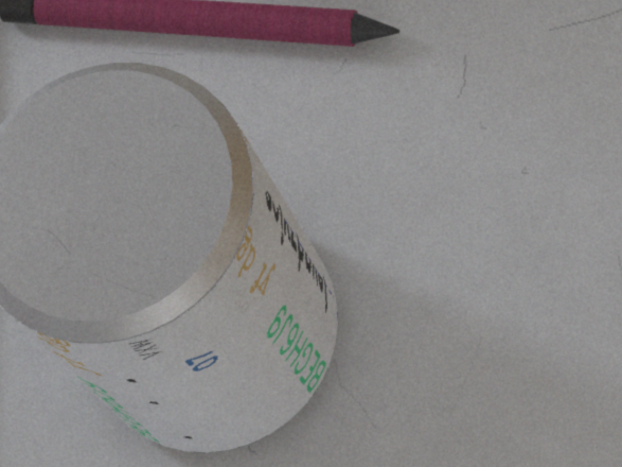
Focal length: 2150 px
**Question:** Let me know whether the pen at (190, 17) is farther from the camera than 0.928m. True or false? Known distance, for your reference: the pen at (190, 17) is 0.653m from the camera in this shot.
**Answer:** False.

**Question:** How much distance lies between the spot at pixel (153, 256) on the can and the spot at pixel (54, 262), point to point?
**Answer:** 0.025m.

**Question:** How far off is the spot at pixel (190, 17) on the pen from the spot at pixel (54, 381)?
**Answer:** 0.118m.

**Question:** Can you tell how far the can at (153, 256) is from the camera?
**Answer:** 0.516m.

